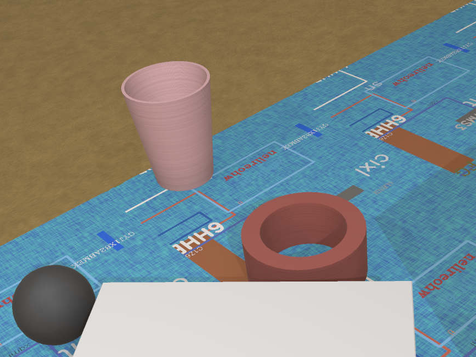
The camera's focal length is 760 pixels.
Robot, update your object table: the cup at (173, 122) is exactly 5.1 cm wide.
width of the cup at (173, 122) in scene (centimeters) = 5.1
